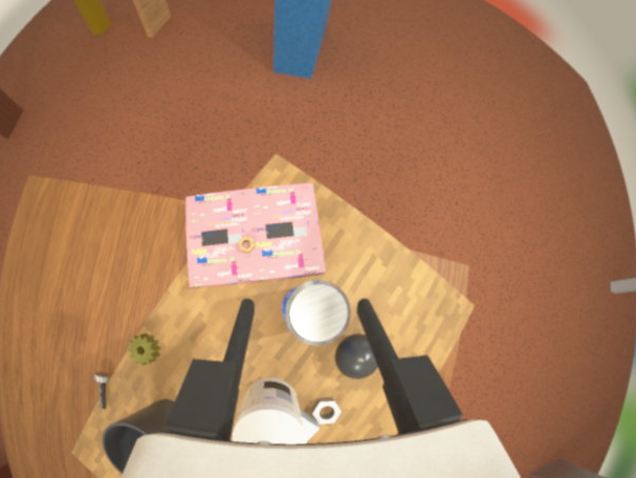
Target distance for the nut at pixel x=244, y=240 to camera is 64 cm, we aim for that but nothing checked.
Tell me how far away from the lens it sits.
The distance from the camera to the nut at pixel x=244, y=240 is 30 cm.

